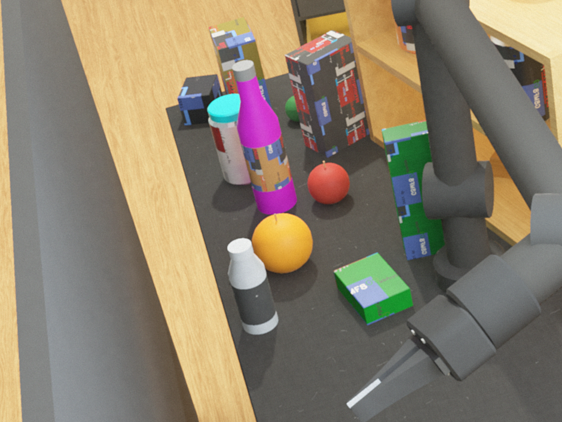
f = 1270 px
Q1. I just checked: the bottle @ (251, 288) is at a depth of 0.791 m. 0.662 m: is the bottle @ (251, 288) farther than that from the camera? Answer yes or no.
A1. yes

